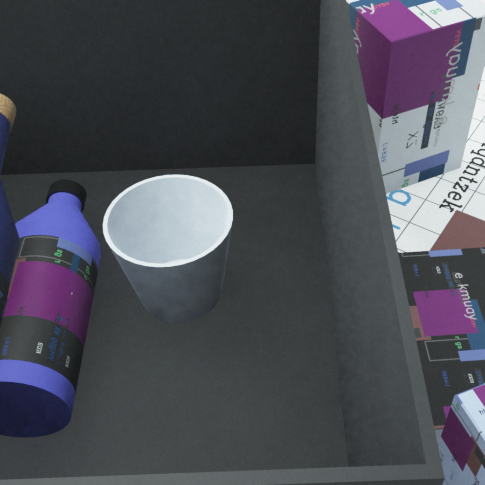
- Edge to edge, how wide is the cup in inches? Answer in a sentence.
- The width across the cup works out to 3.3 inches.
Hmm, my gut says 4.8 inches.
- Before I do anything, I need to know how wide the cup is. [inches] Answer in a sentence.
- The width of the cup is 3.3 inches.
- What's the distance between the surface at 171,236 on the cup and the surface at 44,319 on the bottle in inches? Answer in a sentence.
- Between the surface at 171,236 on the cup and the surface at 44,319 on the bottle, the distance is 5.1 inches.
